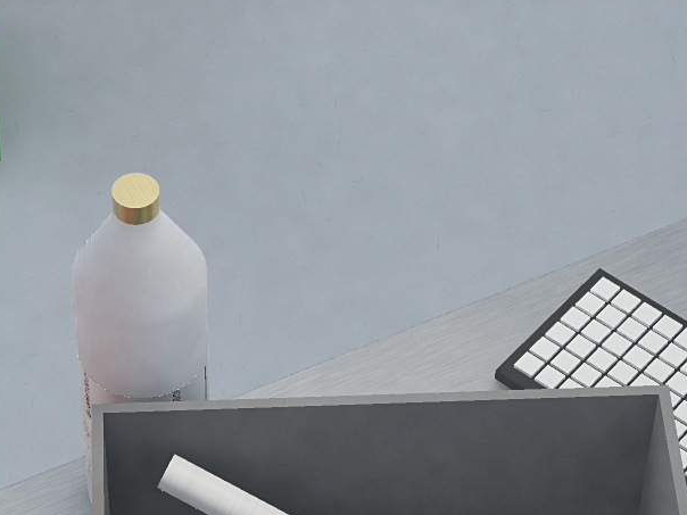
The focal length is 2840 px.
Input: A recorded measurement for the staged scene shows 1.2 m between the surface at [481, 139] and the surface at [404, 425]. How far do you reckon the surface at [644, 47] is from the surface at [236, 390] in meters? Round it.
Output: 0.6 m
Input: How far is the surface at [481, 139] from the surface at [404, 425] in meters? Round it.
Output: 1.2 m
